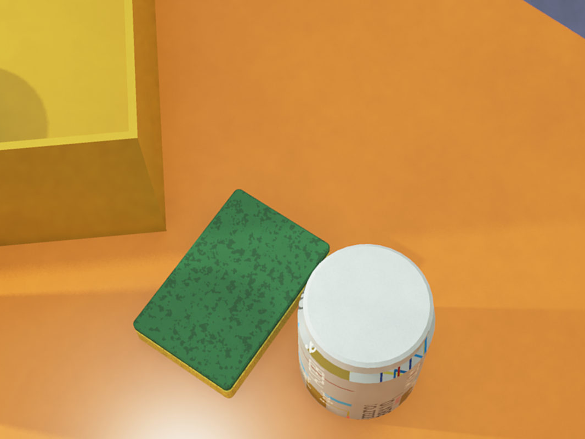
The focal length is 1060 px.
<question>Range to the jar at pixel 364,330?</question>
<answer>roughly 0.509 metres</answer>
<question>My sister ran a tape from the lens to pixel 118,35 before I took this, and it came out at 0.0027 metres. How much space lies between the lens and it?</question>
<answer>Roughly 0.697 metres. The 0.0027 metres figure must have the wrong number or unit.</answer>
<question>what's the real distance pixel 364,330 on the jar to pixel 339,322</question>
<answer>roughly 0.012 metres</answer>
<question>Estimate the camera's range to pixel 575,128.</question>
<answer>roughly 0.668 metres</answer>
